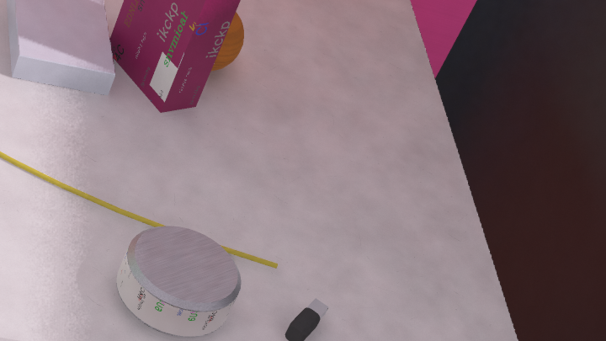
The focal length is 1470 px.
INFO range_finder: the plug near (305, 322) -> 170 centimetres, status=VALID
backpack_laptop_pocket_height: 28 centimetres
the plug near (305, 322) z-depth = 170 centimetres.
